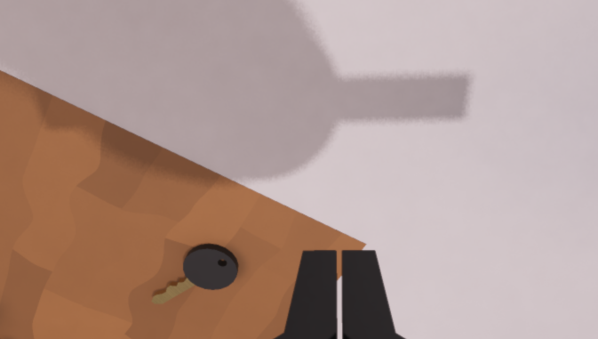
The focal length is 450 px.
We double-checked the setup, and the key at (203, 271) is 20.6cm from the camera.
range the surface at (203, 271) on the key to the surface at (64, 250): 6.3cm
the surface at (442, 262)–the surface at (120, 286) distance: 15.2cm
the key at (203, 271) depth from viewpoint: 20.6cm
